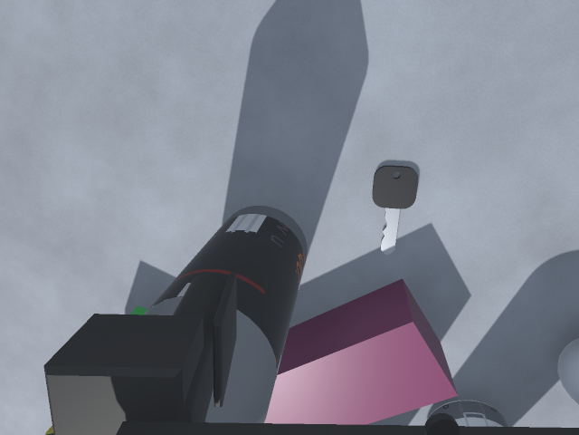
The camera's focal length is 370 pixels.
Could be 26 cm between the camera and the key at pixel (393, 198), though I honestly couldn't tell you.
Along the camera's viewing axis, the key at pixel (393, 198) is 20.7 cm out.
